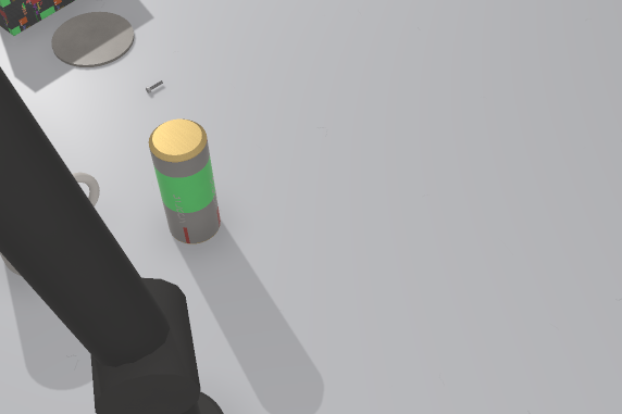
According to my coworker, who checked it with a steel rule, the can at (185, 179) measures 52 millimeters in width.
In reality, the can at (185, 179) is 52 millimeters wide.
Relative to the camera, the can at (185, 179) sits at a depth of 775 millimeters.
